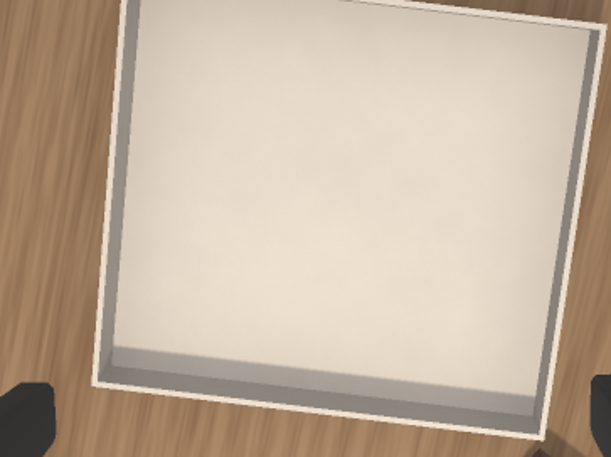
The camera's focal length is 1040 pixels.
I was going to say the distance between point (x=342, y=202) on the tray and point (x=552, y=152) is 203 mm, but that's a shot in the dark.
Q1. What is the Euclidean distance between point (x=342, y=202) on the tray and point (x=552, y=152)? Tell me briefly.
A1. About 94 mm, straight-line.

